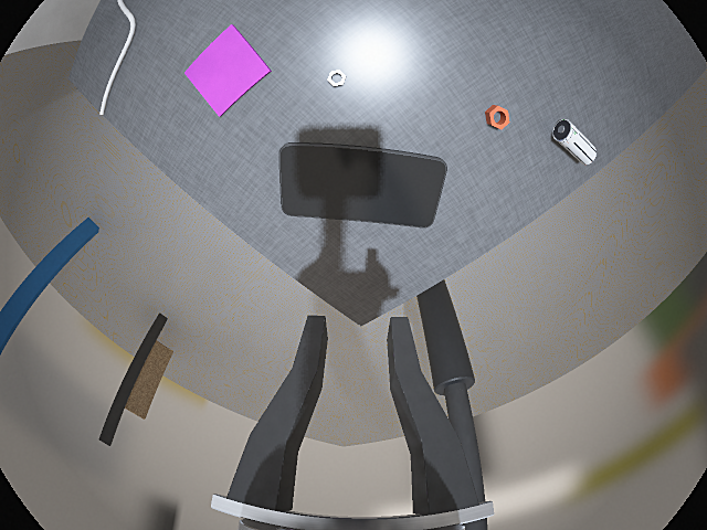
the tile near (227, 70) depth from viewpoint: 15 cm.
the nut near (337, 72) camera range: 16 cm.
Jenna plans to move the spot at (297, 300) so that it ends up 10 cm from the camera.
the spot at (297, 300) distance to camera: 169 cm.
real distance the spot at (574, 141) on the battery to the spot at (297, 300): 169 cm.
